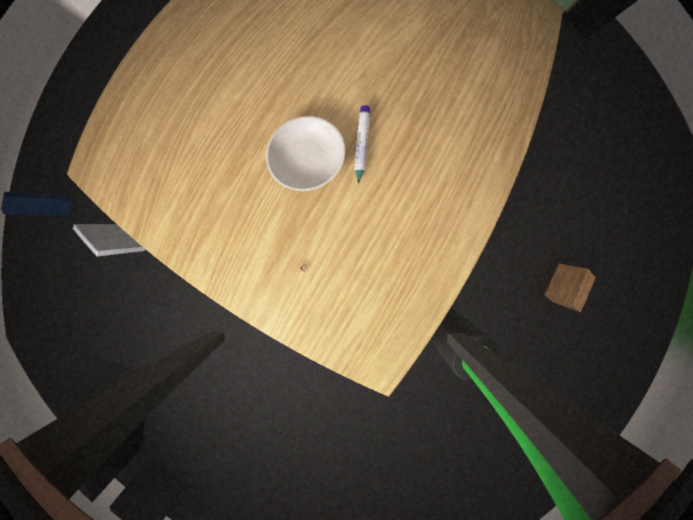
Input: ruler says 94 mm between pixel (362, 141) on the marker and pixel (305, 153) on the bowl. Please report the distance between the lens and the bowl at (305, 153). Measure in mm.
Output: 403 mm.
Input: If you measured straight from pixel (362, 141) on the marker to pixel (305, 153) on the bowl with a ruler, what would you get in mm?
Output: 94 mm.
